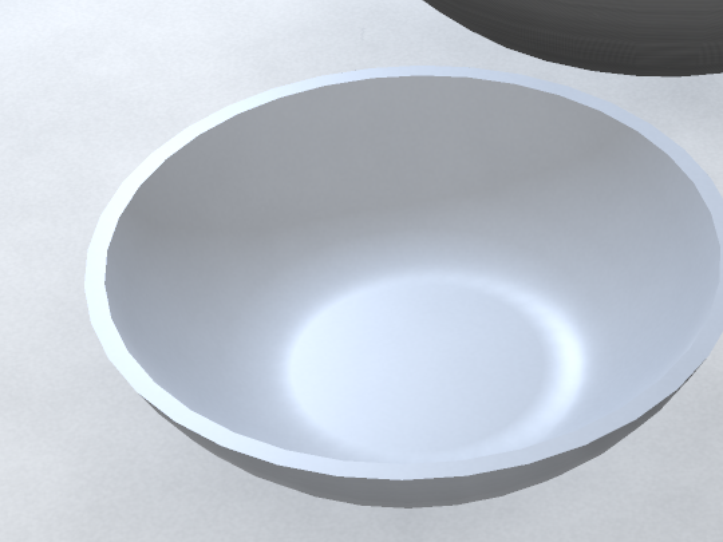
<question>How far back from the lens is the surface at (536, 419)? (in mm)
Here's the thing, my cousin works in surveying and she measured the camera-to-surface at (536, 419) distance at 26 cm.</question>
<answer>260 mm.</answer>
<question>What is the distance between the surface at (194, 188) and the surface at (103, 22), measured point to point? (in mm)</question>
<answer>I get 75 mm.</answer>
